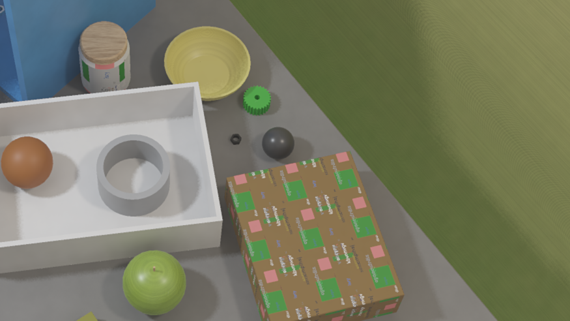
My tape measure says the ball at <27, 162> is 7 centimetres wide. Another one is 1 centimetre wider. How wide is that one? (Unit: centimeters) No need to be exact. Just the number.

8

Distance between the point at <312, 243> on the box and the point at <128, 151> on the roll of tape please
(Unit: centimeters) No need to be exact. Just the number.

29

